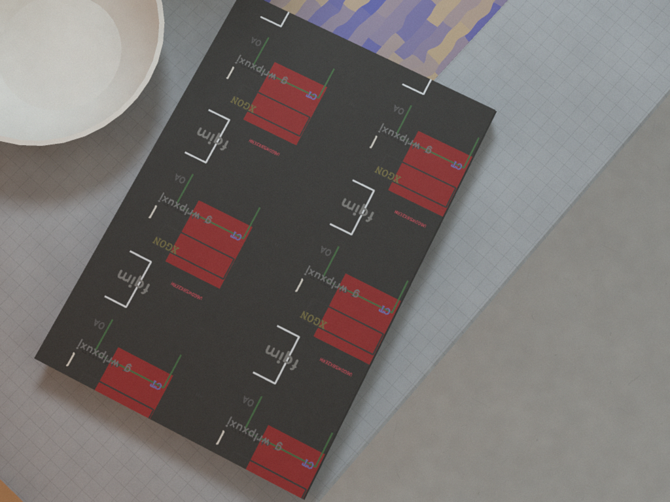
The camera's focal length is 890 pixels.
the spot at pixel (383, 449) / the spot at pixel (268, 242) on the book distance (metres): 0.94
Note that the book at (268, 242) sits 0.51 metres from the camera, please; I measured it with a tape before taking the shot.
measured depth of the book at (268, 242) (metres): 0.51
